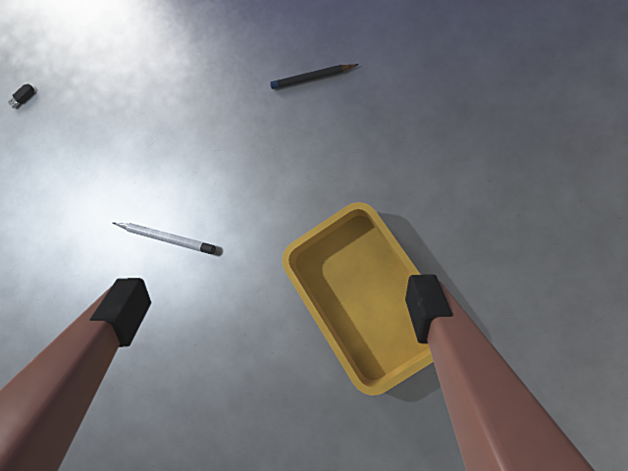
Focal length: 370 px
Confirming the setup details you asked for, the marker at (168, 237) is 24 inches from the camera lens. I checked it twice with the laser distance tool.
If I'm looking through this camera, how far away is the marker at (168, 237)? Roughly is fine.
The z-distance from the camera to the marker at (168, 237) is 24 inches.
